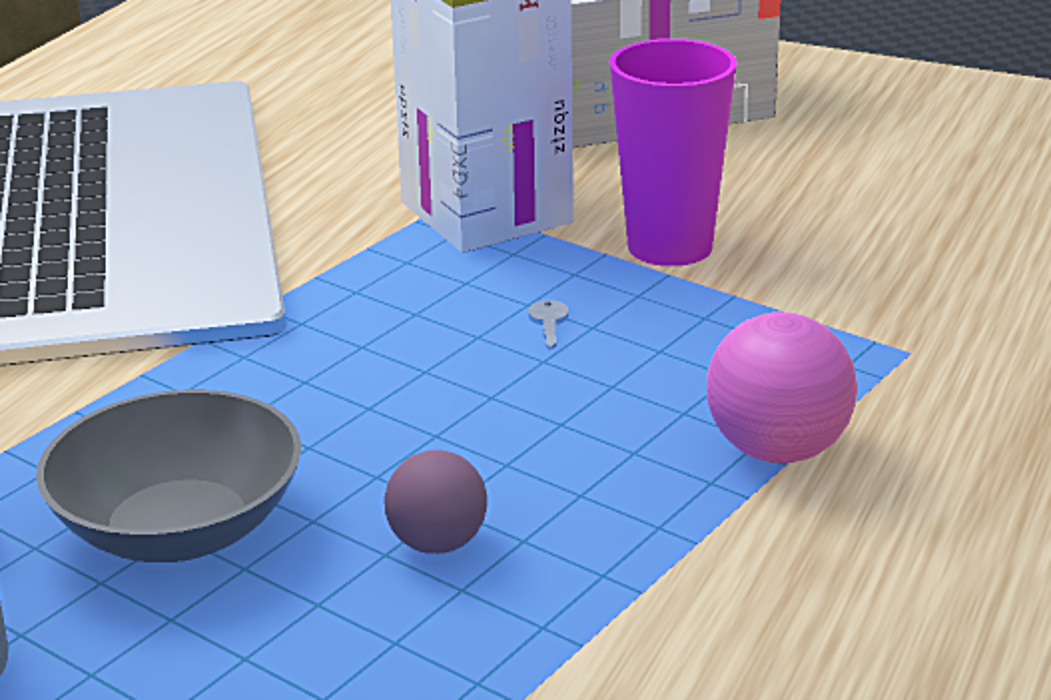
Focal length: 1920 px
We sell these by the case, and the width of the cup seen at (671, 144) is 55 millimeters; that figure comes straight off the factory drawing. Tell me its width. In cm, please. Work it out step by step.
Physical size = 5.5 cm (your figure)
No estimate is needed, so the answer is 5.5 cm.
